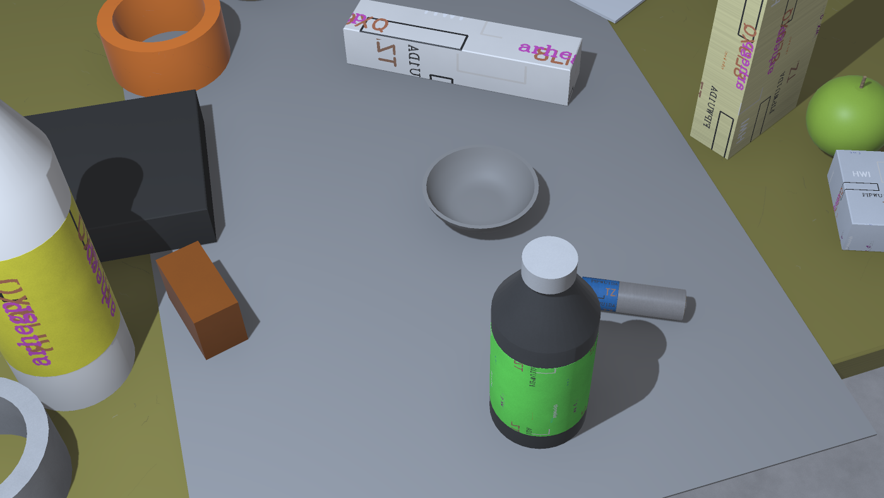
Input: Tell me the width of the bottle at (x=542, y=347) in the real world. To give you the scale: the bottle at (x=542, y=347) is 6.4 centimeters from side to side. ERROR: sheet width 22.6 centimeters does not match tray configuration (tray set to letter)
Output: 6.4 centimeters
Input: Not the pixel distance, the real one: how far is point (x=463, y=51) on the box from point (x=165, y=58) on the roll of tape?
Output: about 25.7 centimeters
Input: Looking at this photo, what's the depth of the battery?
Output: about 77.2 centimeters
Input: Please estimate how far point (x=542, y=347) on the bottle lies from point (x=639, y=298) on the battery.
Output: about 16.4 centimeters
